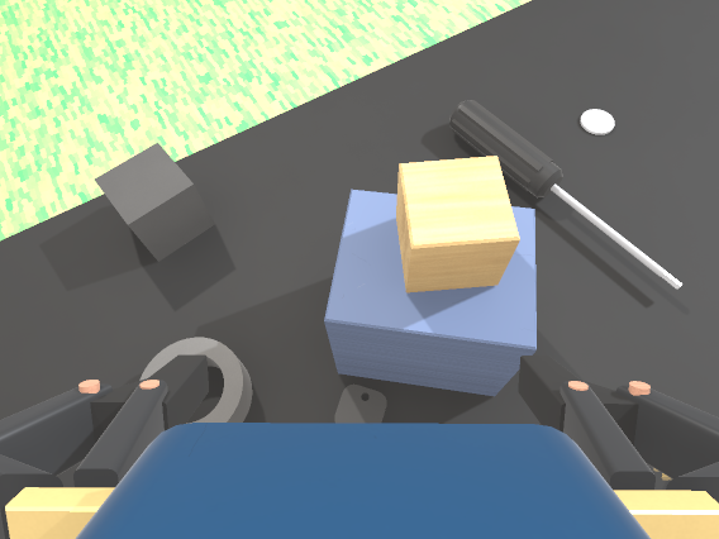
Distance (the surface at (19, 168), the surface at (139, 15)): 57.5 centimetres
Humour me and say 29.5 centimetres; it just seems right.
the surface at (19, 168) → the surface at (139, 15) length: 57.5 centimetres
